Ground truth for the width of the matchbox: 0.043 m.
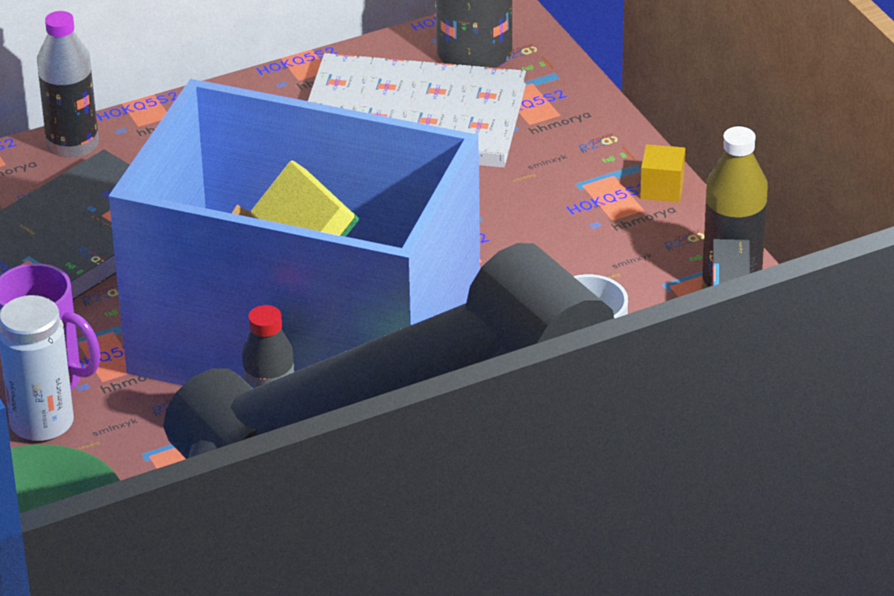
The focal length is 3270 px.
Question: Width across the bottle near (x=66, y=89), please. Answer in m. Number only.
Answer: 0.06

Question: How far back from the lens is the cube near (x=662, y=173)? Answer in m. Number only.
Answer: 3.4

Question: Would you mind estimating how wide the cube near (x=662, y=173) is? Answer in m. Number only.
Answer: 0.04

